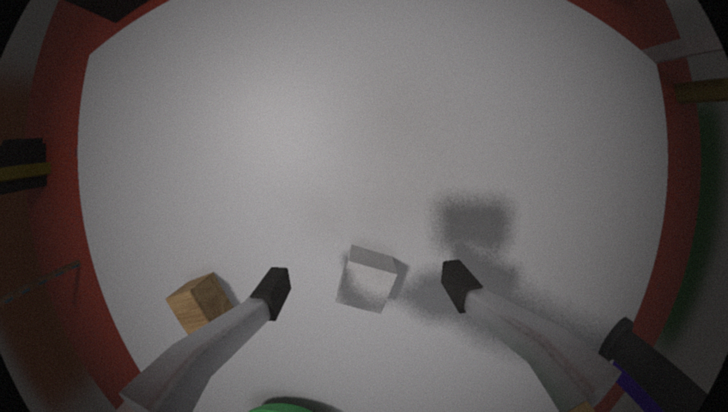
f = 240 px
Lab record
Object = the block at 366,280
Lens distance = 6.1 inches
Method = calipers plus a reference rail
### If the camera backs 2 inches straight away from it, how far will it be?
8.1 inches

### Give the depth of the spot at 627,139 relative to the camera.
6.6 inches

